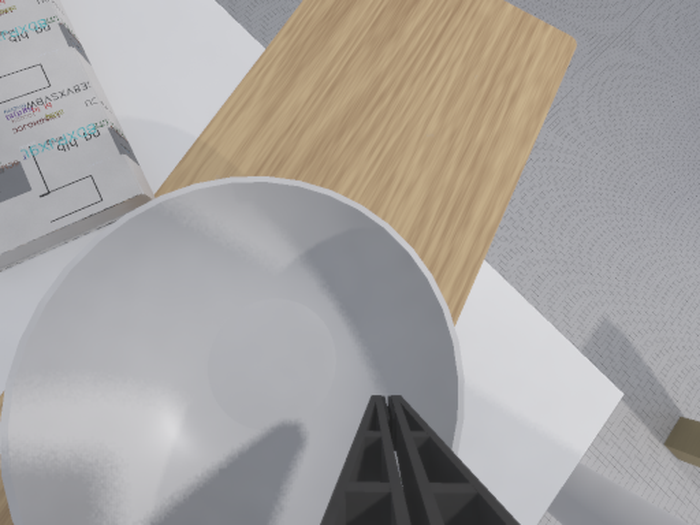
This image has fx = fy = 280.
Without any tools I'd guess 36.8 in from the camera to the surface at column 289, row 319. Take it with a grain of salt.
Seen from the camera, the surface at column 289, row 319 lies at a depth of 7.1 in.
